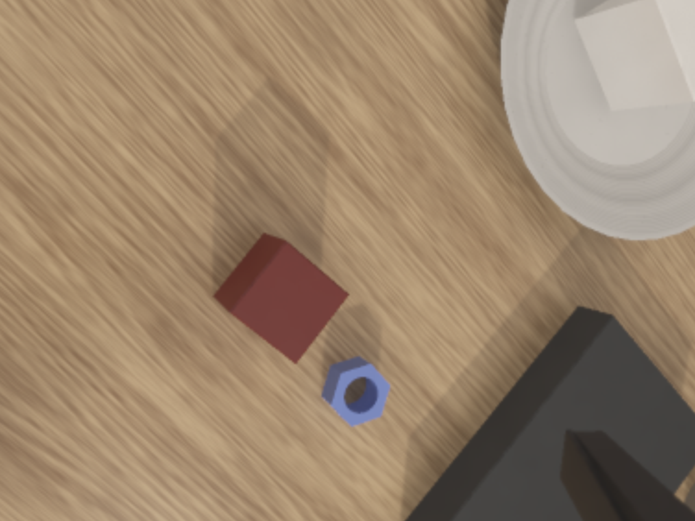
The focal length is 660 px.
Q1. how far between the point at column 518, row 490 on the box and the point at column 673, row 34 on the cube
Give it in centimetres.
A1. About 22 cm, straight-line.

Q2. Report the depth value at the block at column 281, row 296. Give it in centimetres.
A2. About 26.2 cm.

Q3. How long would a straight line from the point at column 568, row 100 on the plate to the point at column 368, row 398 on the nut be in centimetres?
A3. Around 17.9 cm.

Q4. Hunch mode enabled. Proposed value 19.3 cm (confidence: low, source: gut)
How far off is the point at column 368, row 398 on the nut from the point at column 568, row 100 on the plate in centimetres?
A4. About 17.9 cm apart.

